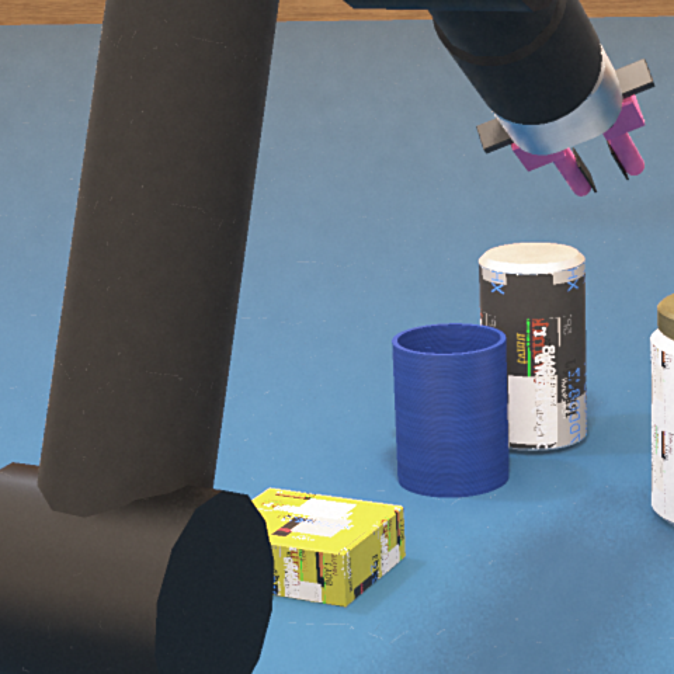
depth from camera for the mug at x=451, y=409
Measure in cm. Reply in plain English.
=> Its depth is about 108.5 cm.
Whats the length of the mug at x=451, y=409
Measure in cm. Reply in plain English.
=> Estimated 11 cm.
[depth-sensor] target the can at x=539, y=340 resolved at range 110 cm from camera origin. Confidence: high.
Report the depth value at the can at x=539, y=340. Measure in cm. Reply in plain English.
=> Based on your figure, 110 cm.
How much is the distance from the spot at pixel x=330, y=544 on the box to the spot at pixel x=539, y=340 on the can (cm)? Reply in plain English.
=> It comes to 23.2 cm.
